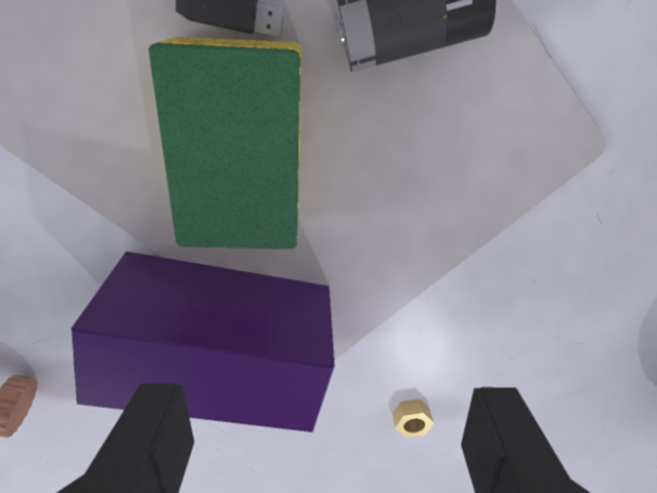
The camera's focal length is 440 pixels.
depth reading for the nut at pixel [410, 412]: 32.7 cm
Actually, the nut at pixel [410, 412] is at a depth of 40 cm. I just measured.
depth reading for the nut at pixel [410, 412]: 40 cm
